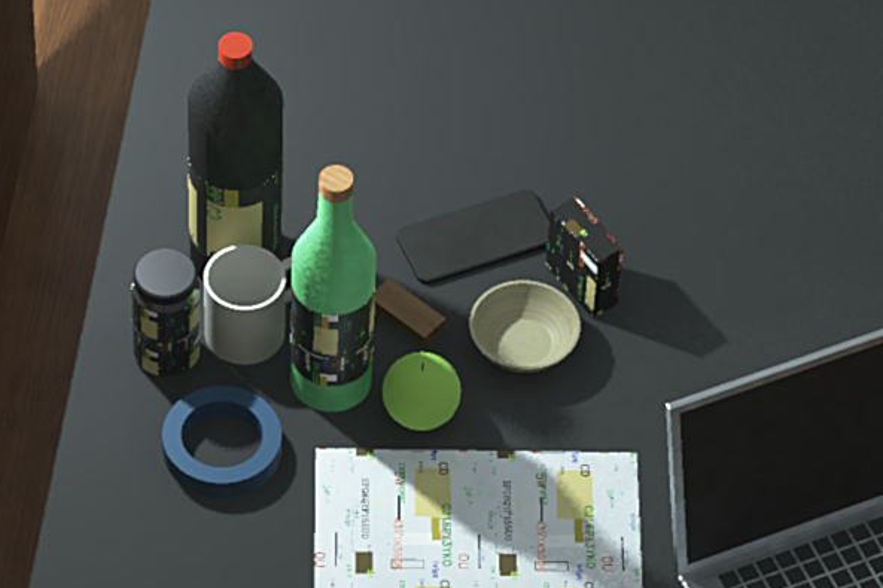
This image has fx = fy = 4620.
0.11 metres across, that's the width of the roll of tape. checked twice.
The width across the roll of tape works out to 0.11 metres.
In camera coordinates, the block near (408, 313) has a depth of 4.42 metres.
